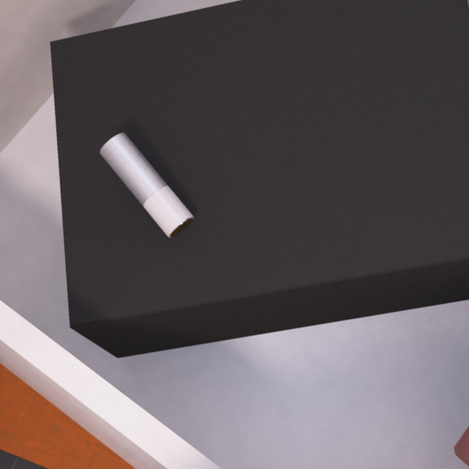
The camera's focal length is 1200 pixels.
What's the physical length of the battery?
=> About 52 mm.
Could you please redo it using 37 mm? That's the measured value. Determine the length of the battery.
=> 37 mm.
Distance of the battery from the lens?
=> About 377 mm.
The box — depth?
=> About 383 mm.
